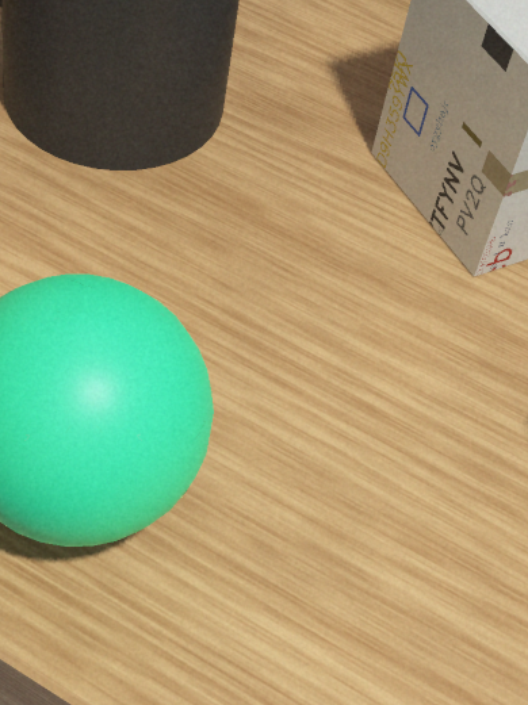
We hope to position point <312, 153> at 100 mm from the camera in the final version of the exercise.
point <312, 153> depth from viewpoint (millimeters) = 465
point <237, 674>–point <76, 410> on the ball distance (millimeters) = 80
